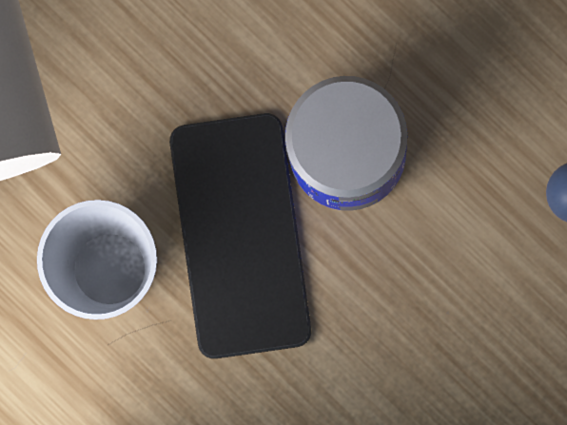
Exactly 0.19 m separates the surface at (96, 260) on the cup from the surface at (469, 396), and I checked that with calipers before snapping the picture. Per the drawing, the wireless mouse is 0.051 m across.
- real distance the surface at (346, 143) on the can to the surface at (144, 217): 0.13 m.
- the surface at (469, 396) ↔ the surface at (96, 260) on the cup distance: 0.19 m.
